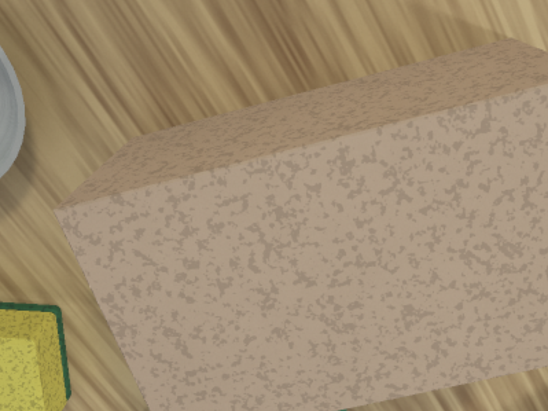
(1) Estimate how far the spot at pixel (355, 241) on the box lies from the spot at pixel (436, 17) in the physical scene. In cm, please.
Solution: 12 centimetres.
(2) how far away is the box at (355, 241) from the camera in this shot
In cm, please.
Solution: 20.2 centimetres.
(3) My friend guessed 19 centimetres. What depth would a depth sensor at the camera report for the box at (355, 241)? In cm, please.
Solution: 20.2 centimetres.
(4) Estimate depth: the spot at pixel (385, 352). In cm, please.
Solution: 21.8 centimetres.
